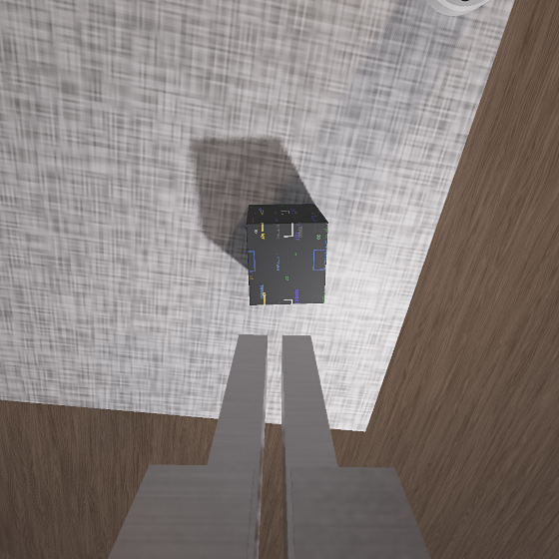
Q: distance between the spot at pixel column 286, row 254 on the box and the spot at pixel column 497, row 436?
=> ~1748 mm
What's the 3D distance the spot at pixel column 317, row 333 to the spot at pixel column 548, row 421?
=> ~1663 mm
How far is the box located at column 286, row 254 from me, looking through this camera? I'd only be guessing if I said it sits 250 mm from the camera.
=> ~372 mm
